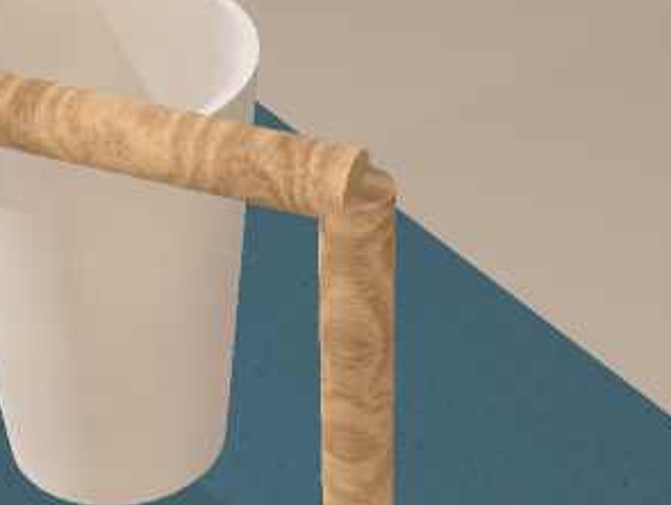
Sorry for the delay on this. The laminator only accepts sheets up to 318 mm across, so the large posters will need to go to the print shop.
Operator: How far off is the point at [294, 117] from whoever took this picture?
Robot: 2390 mm.
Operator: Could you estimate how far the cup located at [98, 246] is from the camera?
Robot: 489 mm.
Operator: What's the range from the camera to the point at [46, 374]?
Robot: 519 mm.
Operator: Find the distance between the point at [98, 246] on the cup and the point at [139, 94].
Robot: 68 mm.
